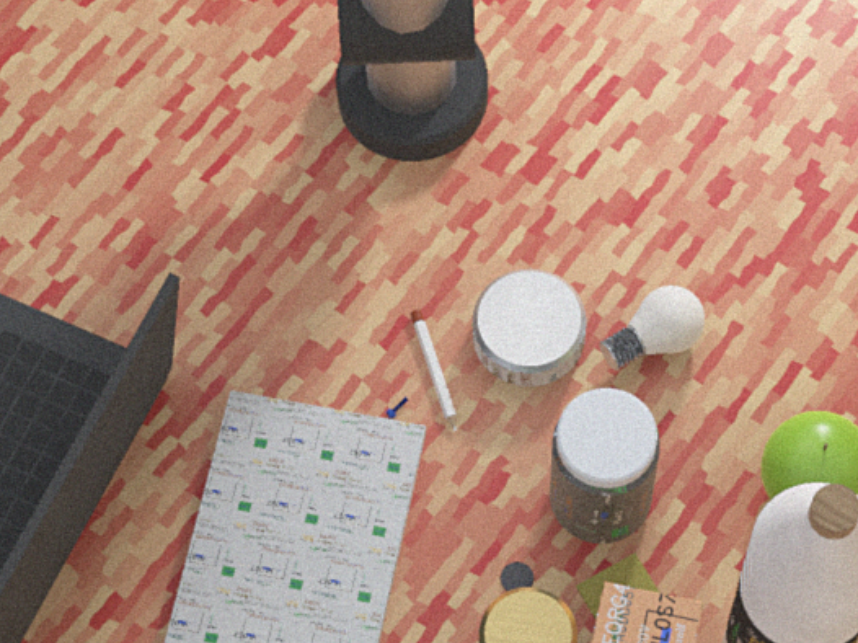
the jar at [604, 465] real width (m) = 0.07
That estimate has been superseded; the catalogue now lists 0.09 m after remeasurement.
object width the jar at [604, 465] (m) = 0.09
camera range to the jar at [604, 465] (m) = 2.08
